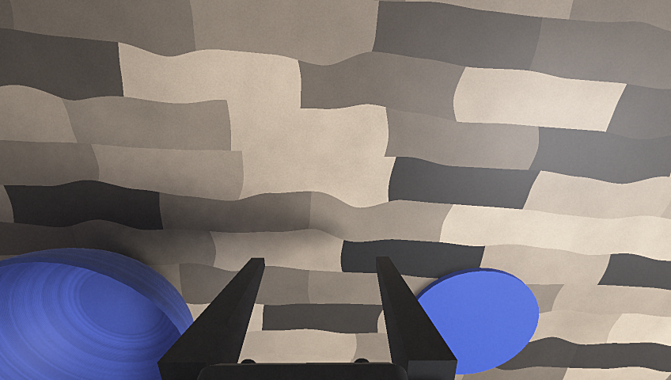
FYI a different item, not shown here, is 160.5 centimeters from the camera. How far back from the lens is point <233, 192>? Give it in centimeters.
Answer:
19.4 centimeters.
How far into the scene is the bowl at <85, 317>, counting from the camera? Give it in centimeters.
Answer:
22.2 centimeters.
